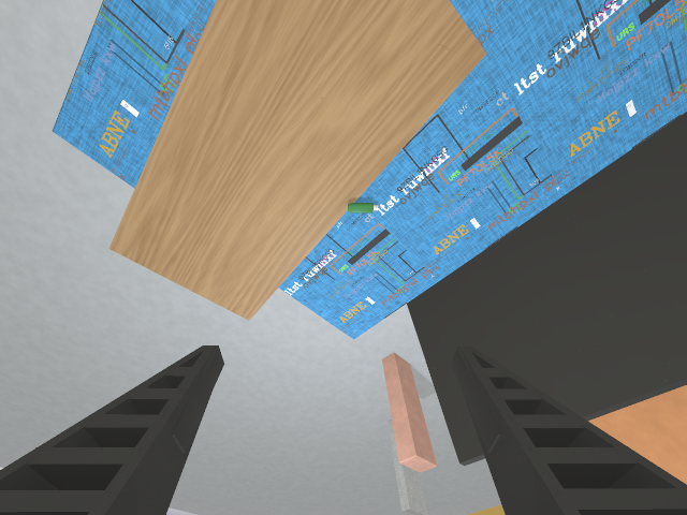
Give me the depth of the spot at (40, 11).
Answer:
approximately 0.851 m
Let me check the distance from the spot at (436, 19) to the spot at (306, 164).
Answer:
approximately 0.204 m
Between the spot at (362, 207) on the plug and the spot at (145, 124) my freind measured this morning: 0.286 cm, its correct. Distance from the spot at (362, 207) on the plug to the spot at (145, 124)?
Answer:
That 0.286 cm doesn't fit this picture. I'd estimate 0.286 m.
